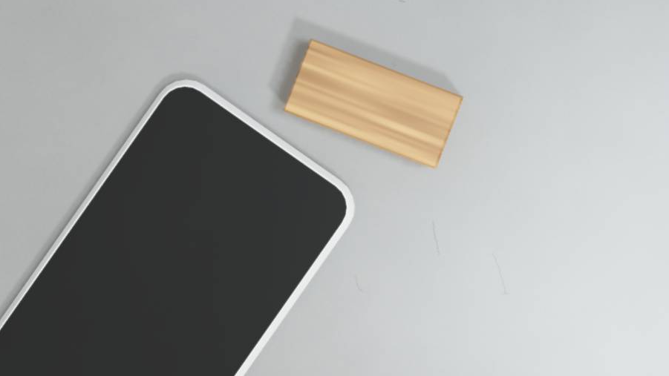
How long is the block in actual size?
1.8 inches
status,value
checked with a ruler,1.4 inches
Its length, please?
1.4 inches
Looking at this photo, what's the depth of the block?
10.7 inches
